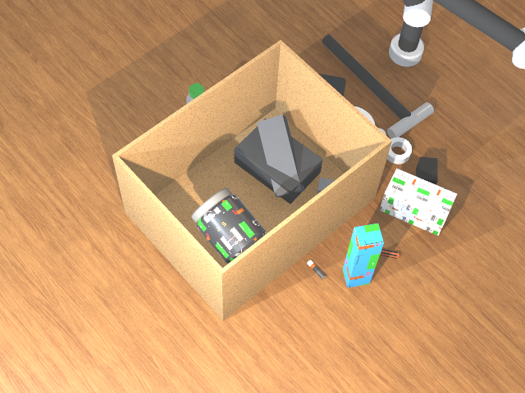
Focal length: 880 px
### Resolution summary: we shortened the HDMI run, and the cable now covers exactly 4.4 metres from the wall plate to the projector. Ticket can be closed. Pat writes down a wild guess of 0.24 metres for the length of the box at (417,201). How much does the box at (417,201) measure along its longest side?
Approximately 0.13 metres

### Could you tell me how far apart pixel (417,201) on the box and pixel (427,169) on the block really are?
Approximately 0.1 metres

